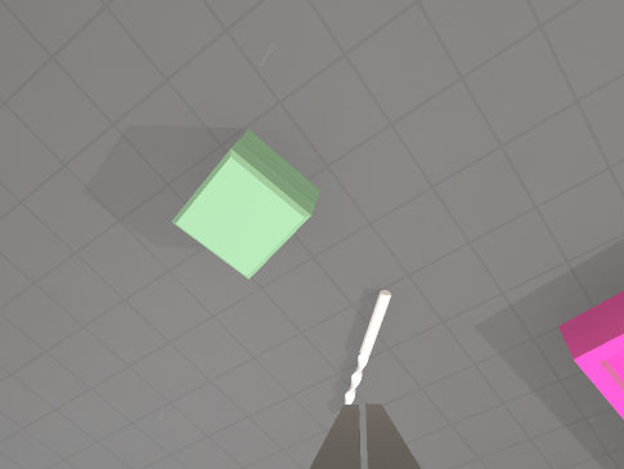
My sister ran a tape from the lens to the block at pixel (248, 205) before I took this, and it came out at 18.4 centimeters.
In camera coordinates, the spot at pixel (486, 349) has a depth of 23.1 centimeters.
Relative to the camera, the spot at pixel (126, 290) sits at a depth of 24.6 centimeters.
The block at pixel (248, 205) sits 18.4 centimeters from the camera.
